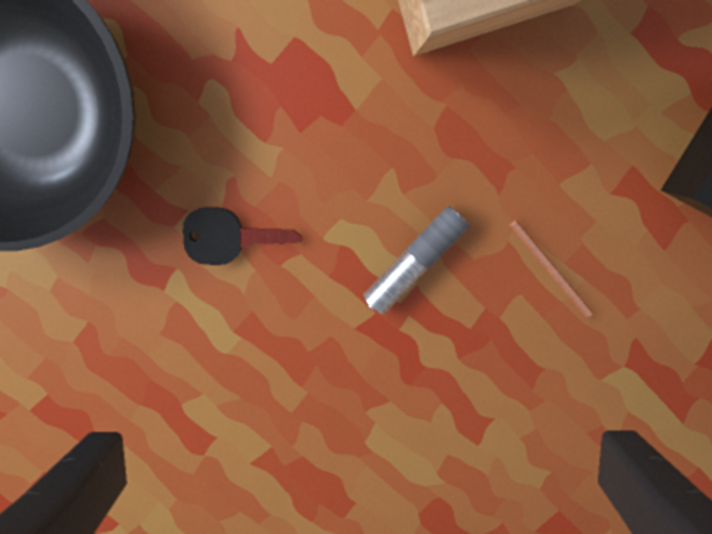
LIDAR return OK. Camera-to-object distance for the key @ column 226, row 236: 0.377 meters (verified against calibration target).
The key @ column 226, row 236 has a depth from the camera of 0.377 meters.
